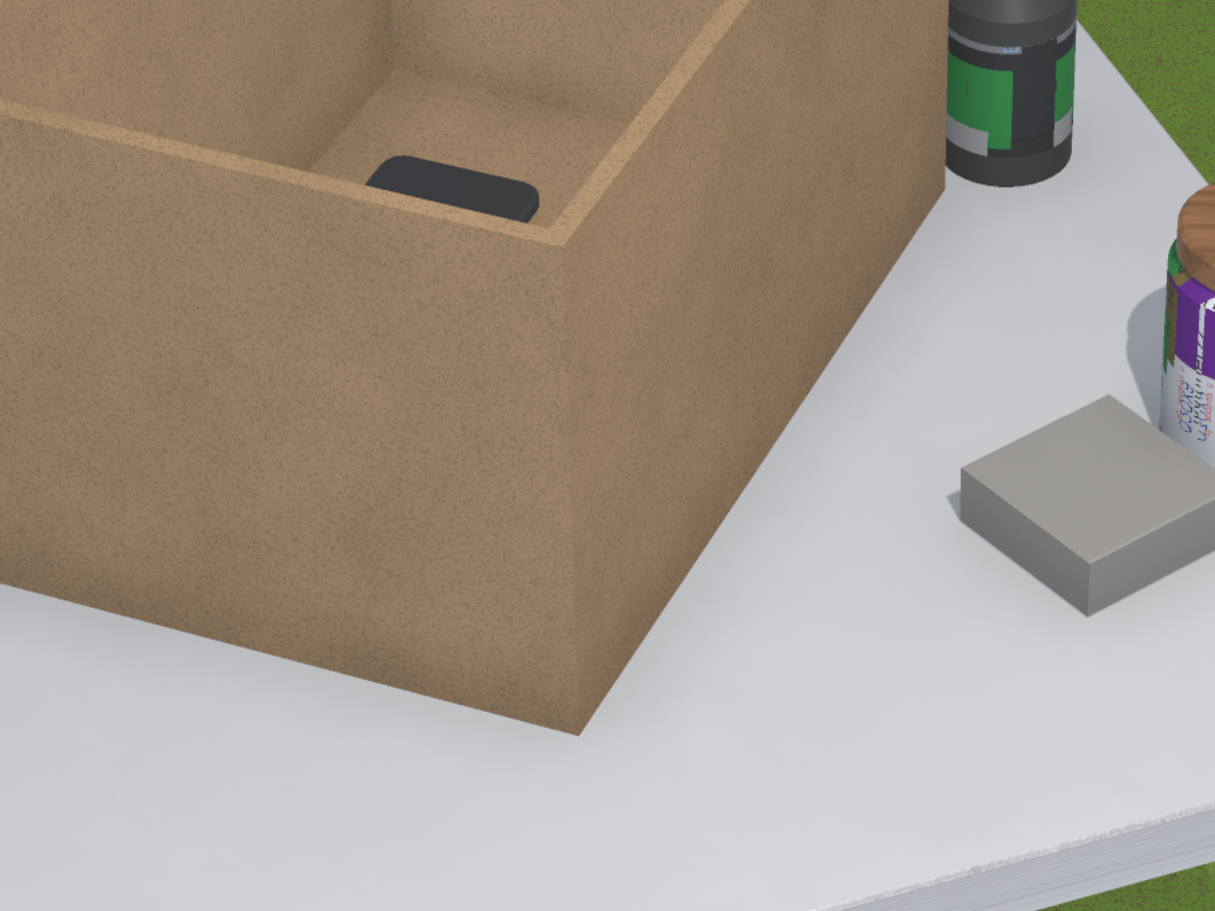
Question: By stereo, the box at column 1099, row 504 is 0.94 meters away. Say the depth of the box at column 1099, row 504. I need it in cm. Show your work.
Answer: Distance ≈ 94.0 cm, as given
There's nothing to calculate: the depth is 94.0 cm.
